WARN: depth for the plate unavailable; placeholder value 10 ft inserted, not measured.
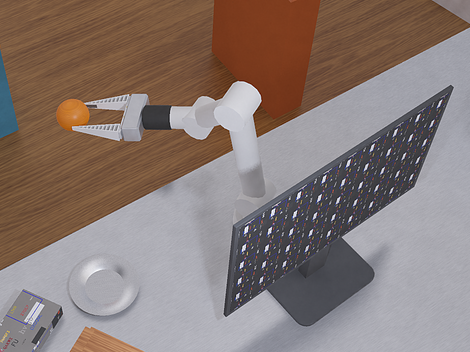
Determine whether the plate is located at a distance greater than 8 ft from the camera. no
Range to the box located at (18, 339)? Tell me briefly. Along the camera's viewing axis, the box located at (18, 339) is 6 ft out.
